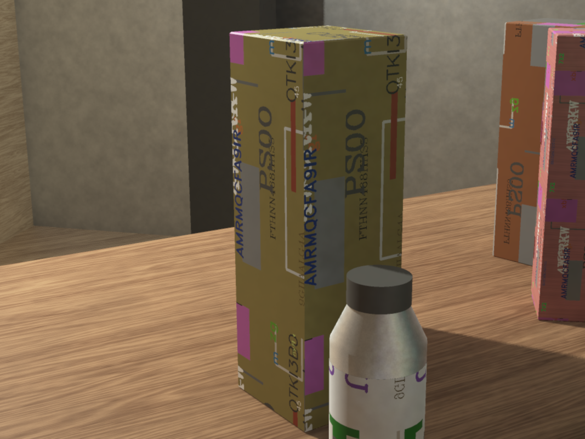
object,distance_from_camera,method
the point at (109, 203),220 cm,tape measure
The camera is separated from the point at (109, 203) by 220 cm.
